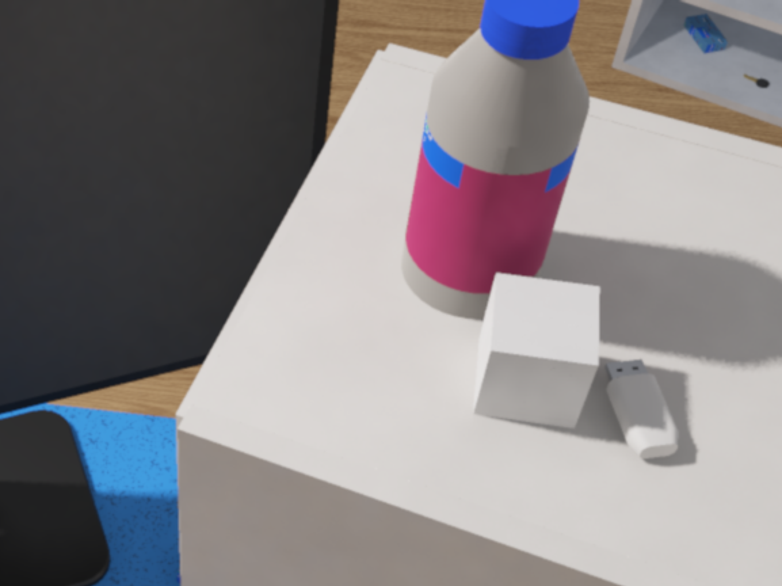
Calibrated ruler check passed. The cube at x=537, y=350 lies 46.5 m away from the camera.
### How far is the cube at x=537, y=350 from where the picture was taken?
46.5 m can't be right. It looks like about 46.5 cm.

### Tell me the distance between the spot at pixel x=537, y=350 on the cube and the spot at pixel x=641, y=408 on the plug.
It comes to 5.1 cm.

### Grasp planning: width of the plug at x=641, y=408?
Close to 1.9 cm.

